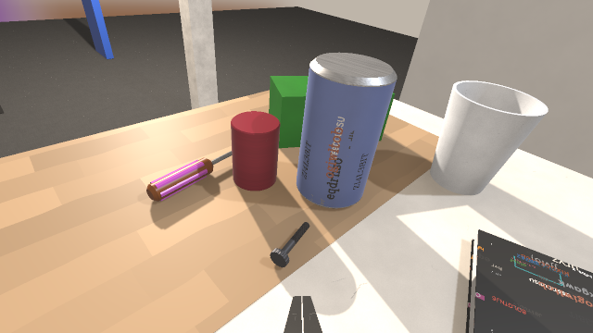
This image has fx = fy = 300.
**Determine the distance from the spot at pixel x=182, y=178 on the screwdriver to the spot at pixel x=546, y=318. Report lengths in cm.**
28.4 centimetres

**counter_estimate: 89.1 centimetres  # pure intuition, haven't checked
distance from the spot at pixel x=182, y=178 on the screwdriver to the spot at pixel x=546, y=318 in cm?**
28.4 centimetres

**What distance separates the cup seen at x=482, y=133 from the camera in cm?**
26.2 centimetres

